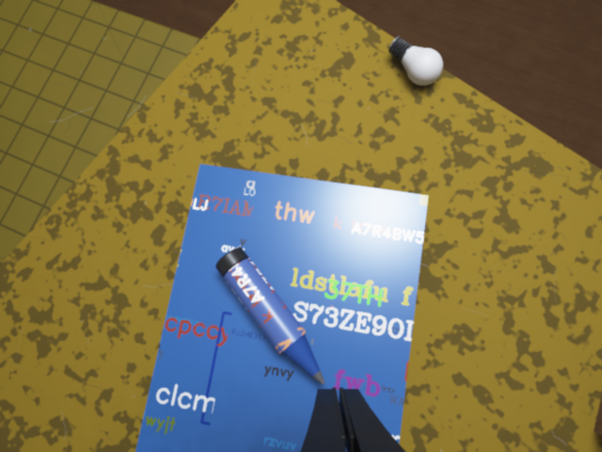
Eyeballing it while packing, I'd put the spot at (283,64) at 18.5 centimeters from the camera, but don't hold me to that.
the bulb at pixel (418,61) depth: 26.5 centimeters
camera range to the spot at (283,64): 29.6 centimeters
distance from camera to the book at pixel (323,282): 24.7 centimeters
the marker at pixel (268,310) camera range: 22.8 centimeters
